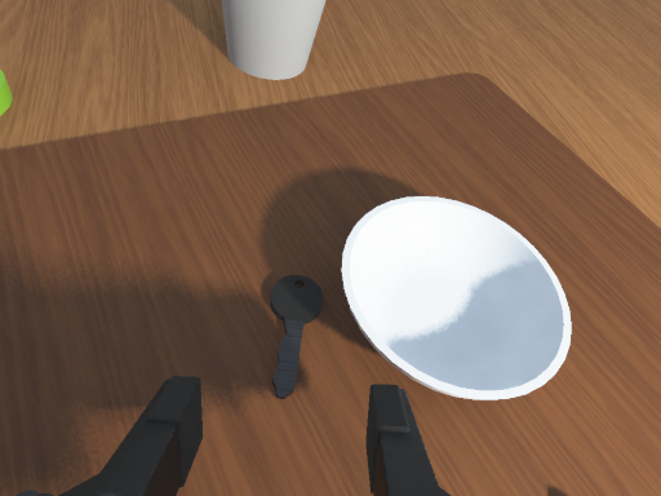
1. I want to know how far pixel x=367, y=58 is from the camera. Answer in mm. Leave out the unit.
321
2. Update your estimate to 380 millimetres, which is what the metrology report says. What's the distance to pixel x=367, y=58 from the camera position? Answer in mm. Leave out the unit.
380
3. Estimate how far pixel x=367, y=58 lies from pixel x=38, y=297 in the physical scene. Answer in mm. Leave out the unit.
300
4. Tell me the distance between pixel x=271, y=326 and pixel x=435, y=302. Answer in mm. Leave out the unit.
83
